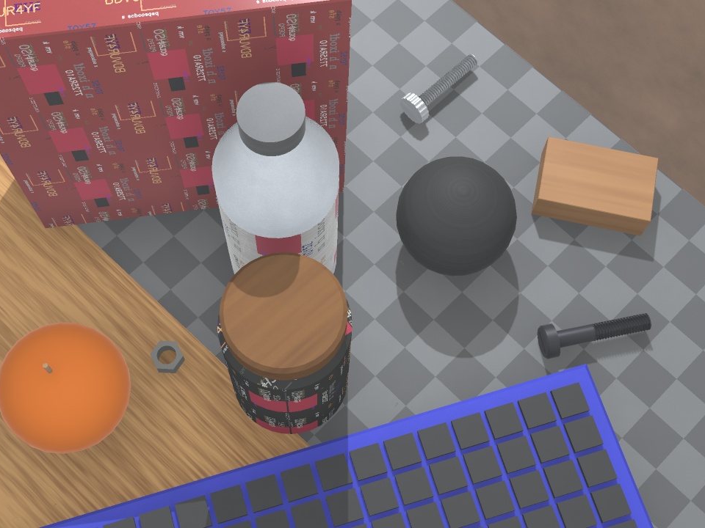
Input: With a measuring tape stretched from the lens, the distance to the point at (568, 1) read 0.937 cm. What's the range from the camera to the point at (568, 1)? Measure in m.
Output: It looks closer to 0.937 m, so I'd double-check that 0.937 cm.
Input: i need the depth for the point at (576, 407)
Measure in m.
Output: 0.572 m
